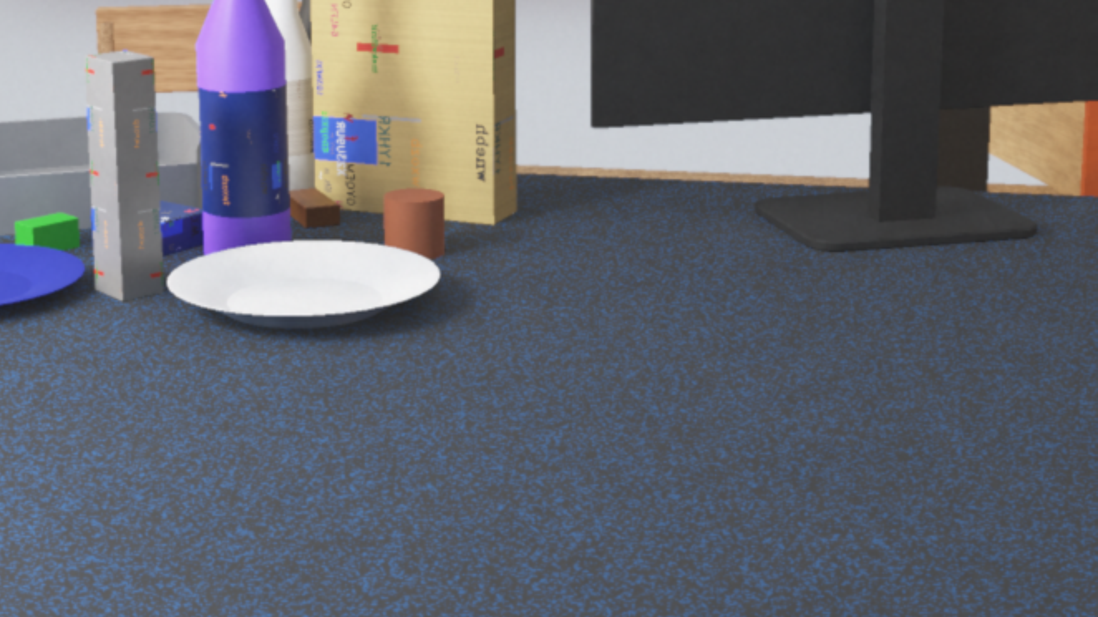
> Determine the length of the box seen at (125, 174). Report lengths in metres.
I'd put the box seen at (125, 174) at 0.2 m.
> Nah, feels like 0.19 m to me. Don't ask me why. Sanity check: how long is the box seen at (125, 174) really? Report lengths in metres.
0.2 m or so.
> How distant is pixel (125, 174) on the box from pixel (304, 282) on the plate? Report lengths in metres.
The distance is about 0.17 m.
